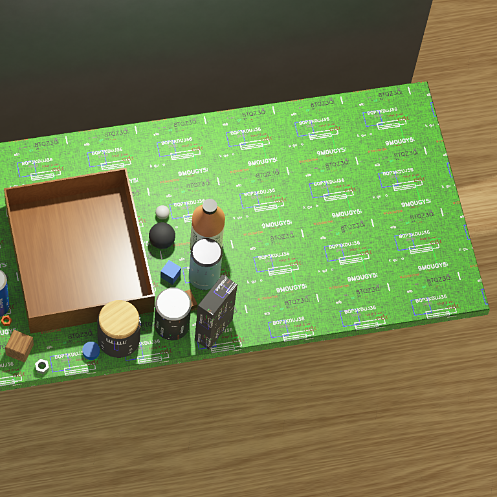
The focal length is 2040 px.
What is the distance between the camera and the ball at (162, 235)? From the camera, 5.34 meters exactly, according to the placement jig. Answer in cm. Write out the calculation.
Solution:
Distance = 534.0 cm (your figure)
No estimate is needed, so the answer is 534.0 cm.
